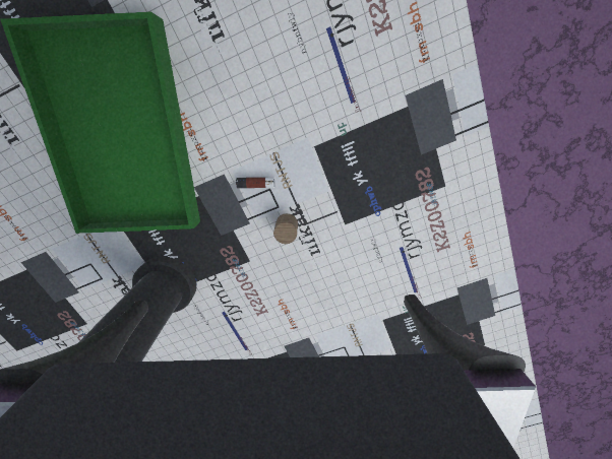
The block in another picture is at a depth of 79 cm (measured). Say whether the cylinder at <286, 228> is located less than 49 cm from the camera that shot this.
yes
